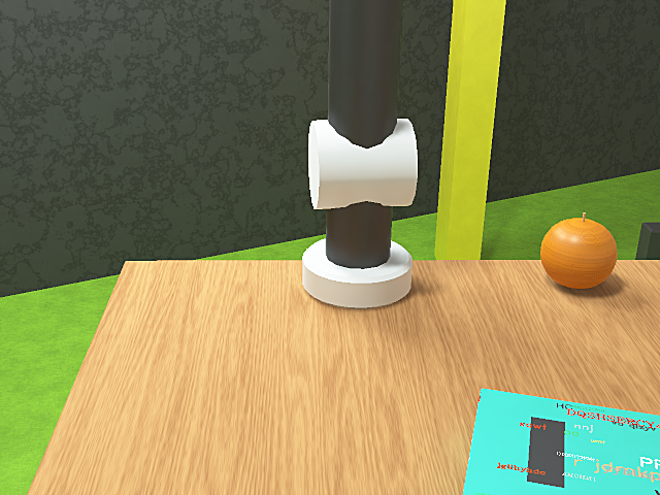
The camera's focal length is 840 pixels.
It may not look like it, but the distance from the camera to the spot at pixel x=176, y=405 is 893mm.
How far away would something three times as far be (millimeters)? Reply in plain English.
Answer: That would be 2679mm.
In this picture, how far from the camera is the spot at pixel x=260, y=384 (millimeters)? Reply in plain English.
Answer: It's 933mm away.
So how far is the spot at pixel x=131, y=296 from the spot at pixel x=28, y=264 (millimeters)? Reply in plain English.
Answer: I get 2790mm.
